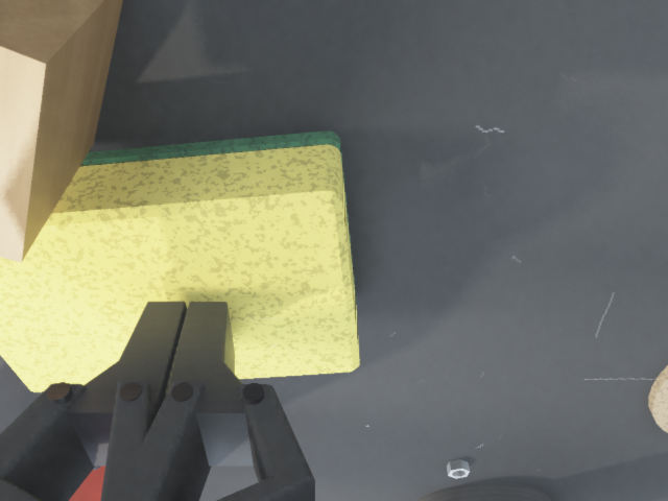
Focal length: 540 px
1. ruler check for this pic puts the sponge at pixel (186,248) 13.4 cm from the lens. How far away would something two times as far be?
26.8 cm
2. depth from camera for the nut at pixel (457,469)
around 26.8 cm
